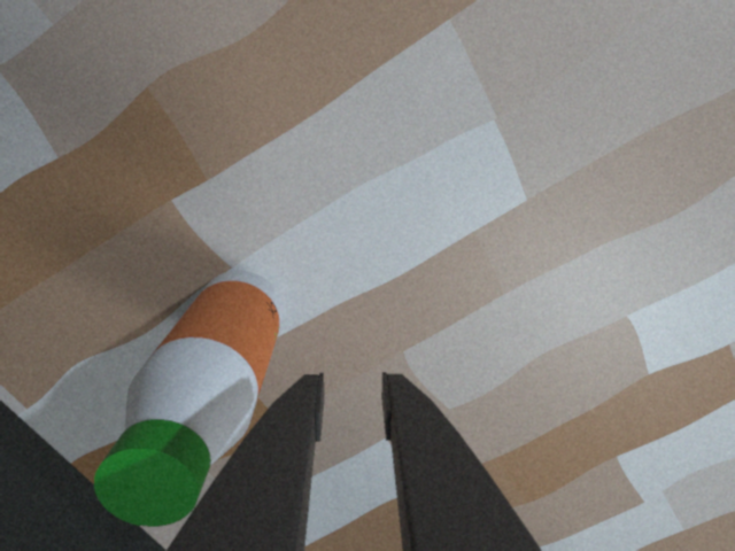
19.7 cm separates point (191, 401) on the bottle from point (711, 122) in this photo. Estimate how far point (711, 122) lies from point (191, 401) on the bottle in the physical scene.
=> 19.7 cm
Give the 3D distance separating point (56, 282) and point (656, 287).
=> Roughly 24.2 cm
